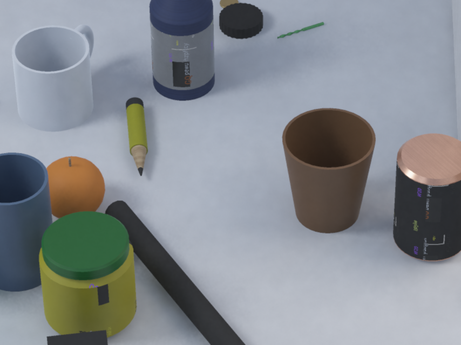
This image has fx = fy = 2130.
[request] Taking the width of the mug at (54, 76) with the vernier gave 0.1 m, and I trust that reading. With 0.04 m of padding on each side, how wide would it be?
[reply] 0.18 m
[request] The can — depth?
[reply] 2.59 m
